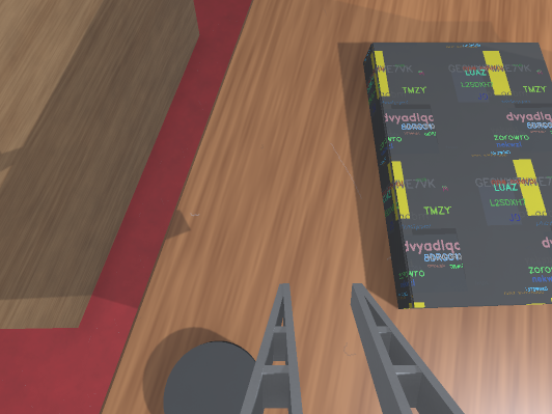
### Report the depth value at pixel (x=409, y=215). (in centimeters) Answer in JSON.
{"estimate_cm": 24.1}

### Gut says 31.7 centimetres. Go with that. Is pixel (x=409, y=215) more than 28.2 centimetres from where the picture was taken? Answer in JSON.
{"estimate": false}

